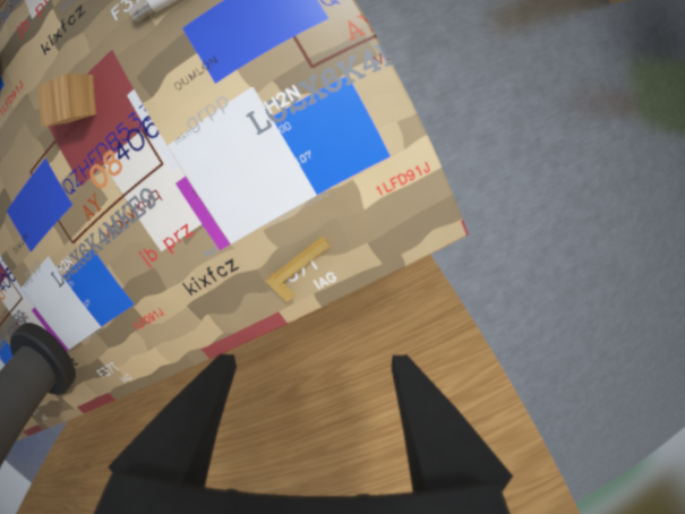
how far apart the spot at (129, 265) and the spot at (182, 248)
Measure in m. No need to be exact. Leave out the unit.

0.05

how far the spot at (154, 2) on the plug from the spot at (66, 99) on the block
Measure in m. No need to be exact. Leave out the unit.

0.08

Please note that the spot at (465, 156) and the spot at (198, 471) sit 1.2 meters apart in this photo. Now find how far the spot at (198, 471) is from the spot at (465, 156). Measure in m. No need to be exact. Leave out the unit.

1.2

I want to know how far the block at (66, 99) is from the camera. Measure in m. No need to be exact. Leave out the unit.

0.16

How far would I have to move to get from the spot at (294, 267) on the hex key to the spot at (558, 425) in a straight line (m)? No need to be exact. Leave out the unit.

2.43

